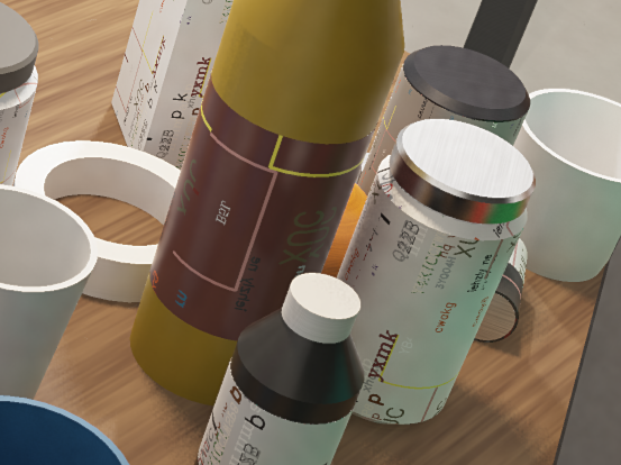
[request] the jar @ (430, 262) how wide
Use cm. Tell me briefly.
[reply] Around 6.9 centimetres across.
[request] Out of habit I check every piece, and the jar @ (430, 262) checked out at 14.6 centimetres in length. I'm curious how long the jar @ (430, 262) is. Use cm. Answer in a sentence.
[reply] It's 14.6 centimetres long.
